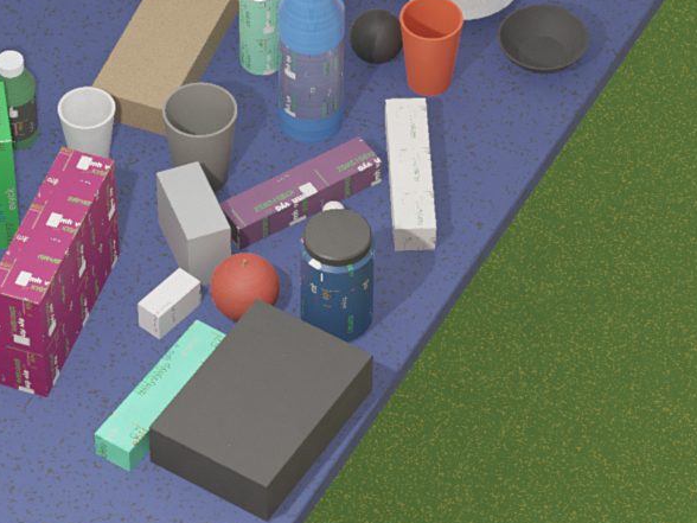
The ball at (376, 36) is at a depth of 14.2 feet.
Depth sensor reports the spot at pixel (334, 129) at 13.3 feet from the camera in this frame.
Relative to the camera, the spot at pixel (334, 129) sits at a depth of 13.3 feet.
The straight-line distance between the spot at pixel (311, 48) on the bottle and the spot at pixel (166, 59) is 0.7 feet.
